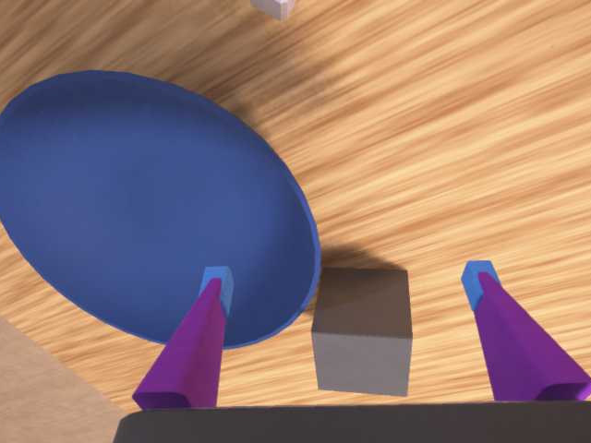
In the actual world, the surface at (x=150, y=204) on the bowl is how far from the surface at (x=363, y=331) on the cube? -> Straight line: 15 centimeters.
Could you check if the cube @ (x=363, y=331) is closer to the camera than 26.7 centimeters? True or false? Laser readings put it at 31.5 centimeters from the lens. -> False.
